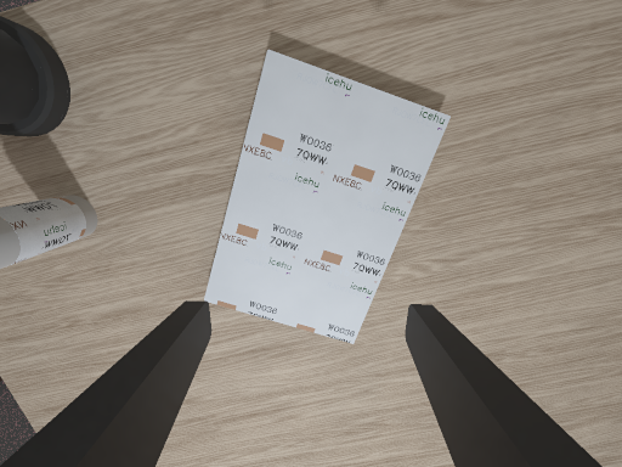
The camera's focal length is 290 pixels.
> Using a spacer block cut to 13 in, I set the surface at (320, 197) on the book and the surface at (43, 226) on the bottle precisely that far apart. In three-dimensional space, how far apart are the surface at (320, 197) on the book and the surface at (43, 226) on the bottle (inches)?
13 in
